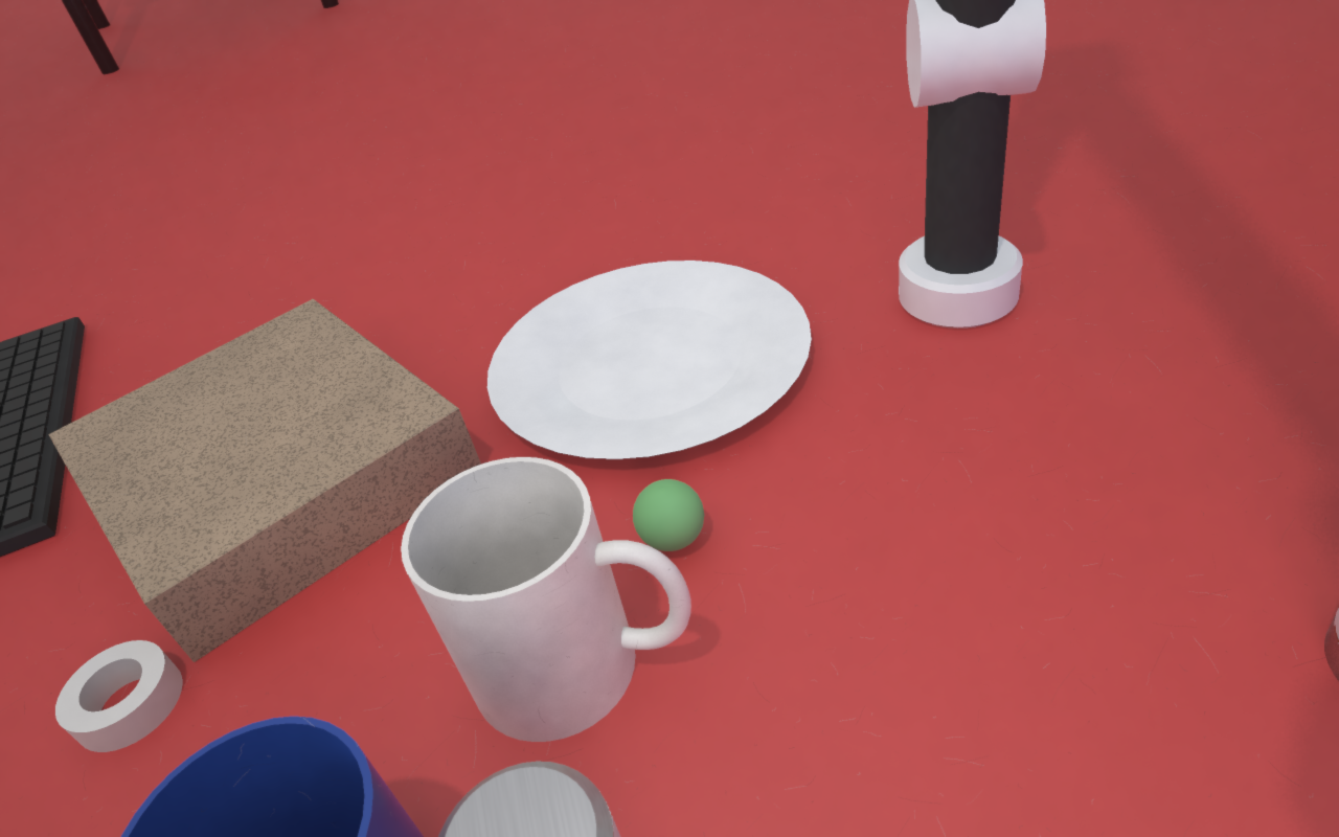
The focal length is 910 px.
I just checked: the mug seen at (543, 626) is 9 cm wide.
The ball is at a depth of 46.9 cm.
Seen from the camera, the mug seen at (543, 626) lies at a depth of 36.9 cm.
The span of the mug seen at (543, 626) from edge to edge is 9 cm.
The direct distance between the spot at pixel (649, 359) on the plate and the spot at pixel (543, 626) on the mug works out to 28.8 cm.
